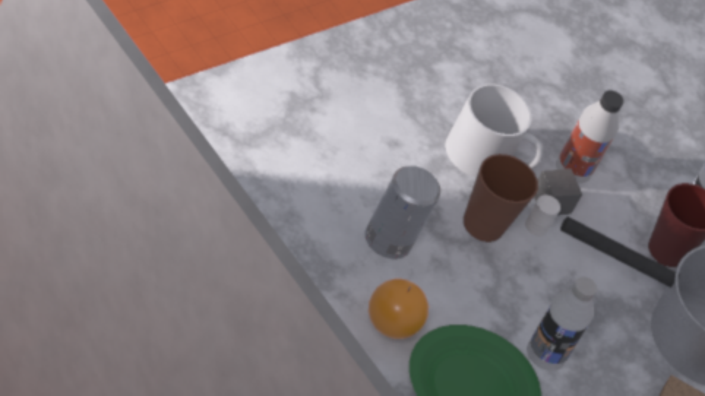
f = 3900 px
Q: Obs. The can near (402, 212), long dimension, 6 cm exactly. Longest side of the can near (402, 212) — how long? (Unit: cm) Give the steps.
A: Real size ≈ 6.0 cm (given)
No estimate is needed, so the answer is 6.0 cm.
